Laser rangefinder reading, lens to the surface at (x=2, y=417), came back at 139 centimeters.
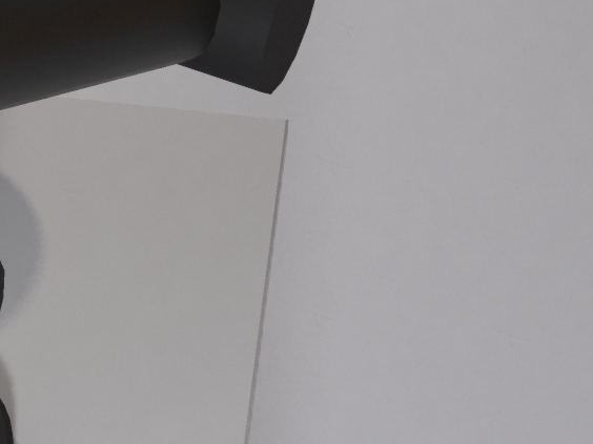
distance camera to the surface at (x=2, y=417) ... 139 centimeters.
